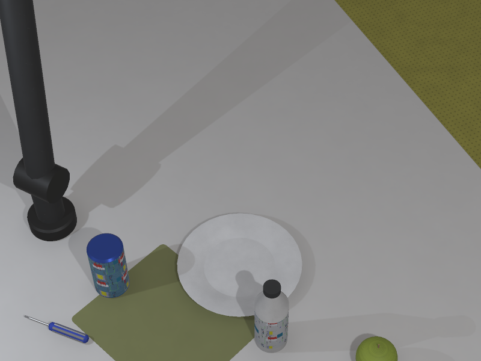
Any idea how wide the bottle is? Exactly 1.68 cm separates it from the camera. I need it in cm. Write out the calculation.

1.68 cm can't be right, so I'll go by the picture.
Distance from the camera ≈ 167.8 cm
Edges: (254, 316), (288, 316)
Size in pixels = 288 - 254 = 34 px
Focal length ≈ 980 px
Actual size = distance from the camera × size in pixels / focal length = 167.8 × 34 / 980 = 5.8 cm
